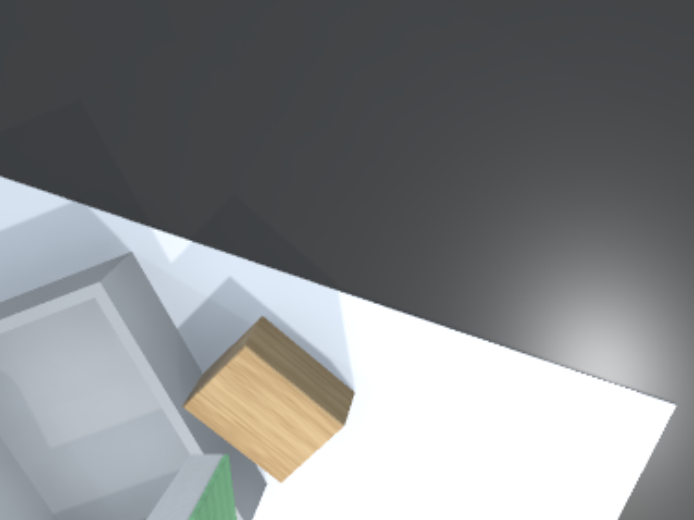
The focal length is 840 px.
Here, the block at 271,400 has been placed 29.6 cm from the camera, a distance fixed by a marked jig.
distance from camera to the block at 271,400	29.6 cm
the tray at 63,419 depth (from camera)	33.7 cm
